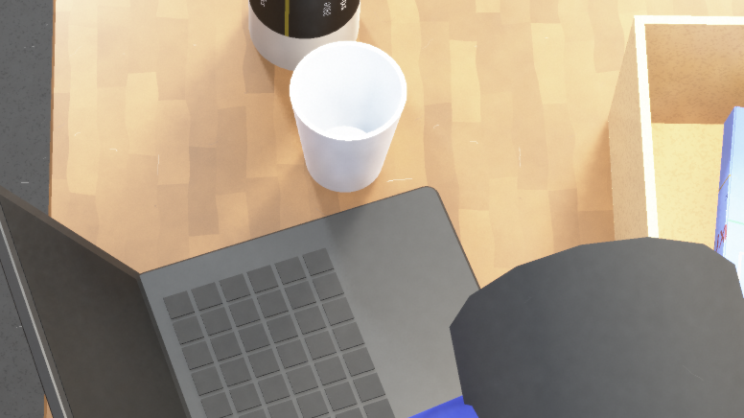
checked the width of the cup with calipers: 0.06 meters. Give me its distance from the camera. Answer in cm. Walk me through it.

Actual size ≈ 6.0 cm (your figure)
Edge pixels: (291, 96), (393, 132)
Size in pixels = sqrt((393 - 291)^2 + (132 - 96)^2) = 108 px
Focal length ≈ 2210 px
Depth = focal length * actual size / size in pixels = 2210 * 6.0 / 108 = 122.8 cm
